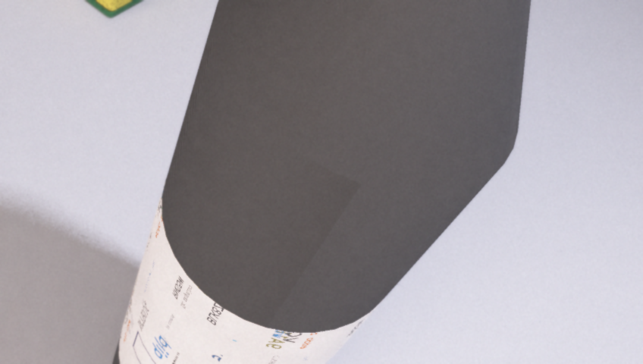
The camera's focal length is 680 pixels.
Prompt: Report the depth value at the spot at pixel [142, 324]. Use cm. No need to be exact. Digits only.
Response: 26

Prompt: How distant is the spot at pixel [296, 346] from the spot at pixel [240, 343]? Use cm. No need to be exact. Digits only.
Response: 2

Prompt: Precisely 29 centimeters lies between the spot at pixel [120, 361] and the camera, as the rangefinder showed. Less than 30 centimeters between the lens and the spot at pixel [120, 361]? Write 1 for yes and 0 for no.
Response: 1

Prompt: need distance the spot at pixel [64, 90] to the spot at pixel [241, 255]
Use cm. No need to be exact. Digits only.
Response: 28

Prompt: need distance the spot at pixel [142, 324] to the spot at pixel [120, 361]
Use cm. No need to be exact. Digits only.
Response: 5

